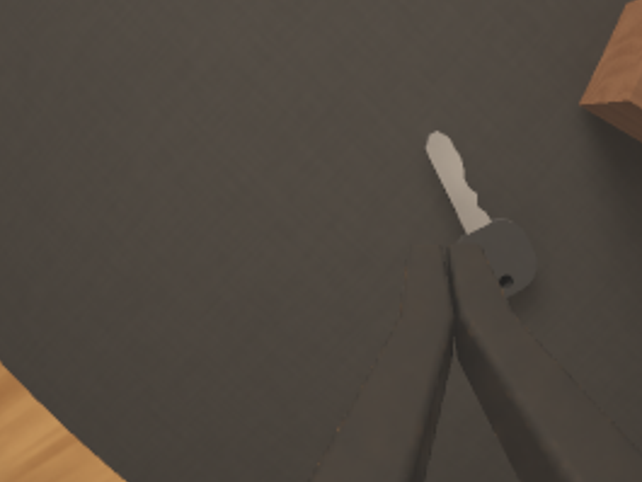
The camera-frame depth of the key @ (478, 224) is 16 centimetres.
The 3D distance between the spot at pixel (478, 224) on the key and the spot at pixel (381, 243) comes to 2.7 centimetres.
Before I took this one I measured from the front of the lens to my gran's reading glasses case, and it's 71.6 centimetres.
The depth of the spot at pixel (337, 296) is 16.9 centimetres.
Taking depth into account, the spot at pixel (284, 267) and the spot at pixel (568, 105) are 9 centimetres apart.
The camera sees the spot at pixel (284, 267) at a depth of 16.8 centimetres.
